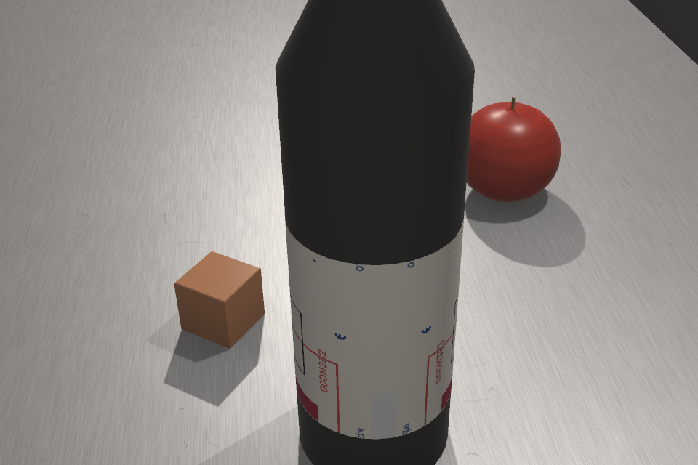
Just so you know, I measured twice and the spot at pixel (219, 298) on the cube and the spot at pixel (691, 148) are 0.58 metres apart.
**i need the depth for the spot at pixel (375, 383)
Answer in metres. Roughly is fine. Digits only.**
0.55

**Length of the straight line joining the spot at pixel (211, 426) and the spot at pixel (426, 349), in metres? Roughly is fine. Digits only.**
0.2

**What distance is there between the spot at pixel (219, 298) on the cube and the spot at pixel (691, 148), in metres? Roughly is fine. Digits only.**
0.58

